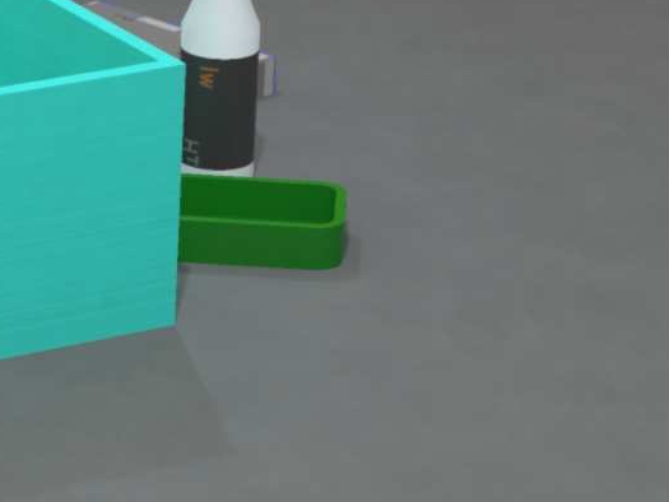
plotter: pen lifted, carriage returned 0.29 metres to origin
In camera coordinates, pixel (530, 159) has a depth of 3.18 metres.
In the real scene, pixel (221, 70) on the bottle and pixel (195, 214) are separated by 0.1 metres, point to point.
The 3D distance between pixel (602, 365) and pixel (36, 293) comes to 0.35 metres.
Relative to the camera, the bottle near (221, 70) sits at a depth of 3.06 metres.
